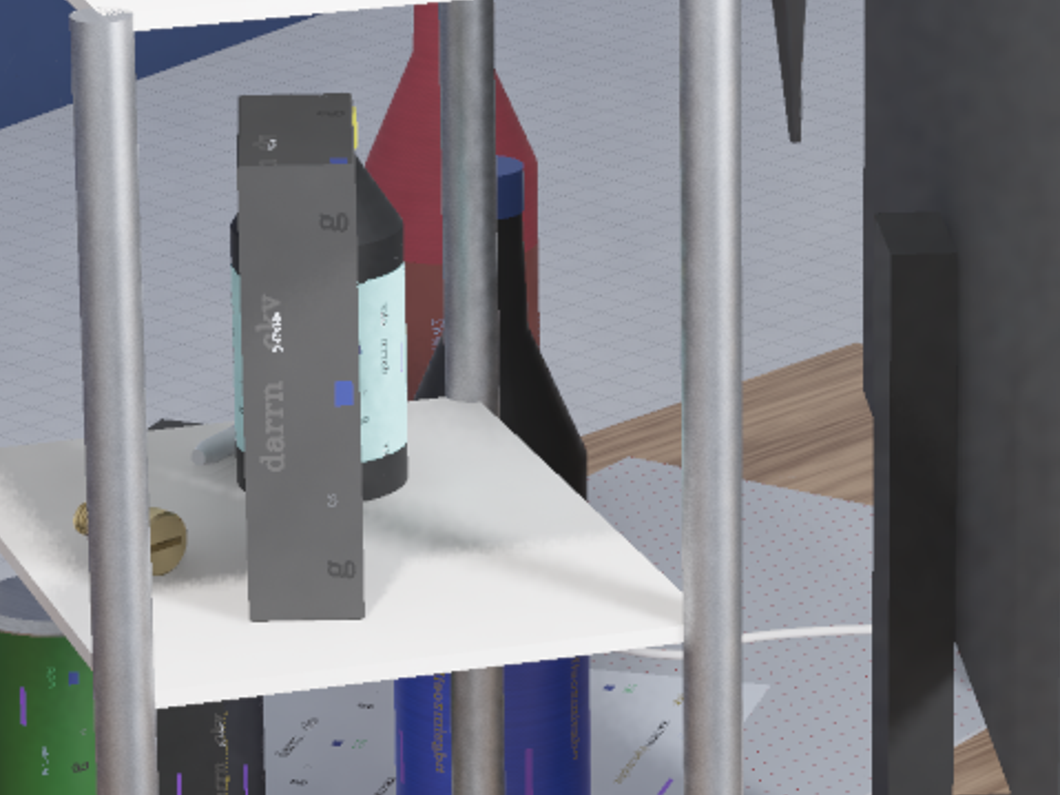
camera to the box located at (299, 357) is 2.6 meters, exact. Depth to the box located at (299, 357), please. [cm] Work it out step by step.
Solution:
Distance from the camera ≈ 260.0 cm (from the question)
No estimate is needed, so the answer is 260.0 cm.
